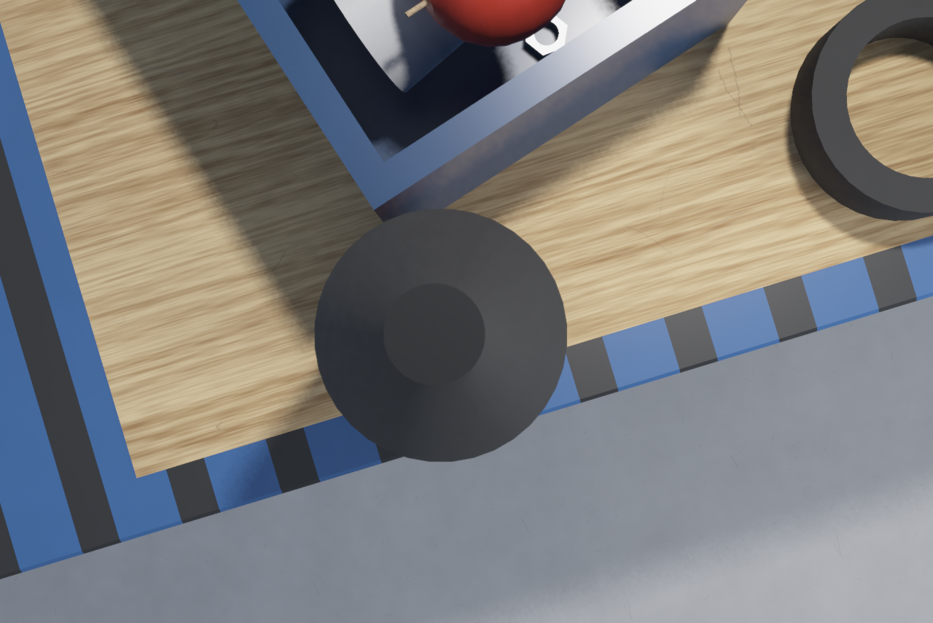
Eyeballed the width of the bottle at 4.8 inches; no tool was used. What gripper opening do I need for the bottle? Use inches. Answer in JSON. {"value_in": 3.4}
